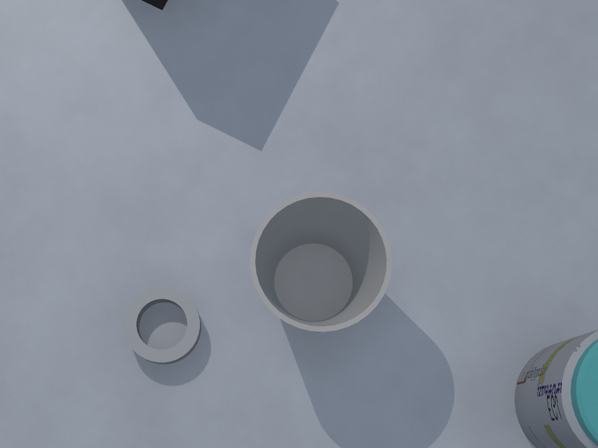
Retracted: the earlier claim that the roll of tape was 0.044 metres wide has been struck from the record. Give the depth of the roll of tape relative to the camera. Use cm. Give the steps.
Actual span ≈ 4.9 cm
Endpoints: (135, 297), (190, 352)
Span in the image = sqrt((190 - 135)^2 + (352 - 297)^2) = 78 px
Focal length ≈ 1210 px
Depth = focal length * actual span / span in the image = 1210 * 4.9 / 78 = 76.0 cm
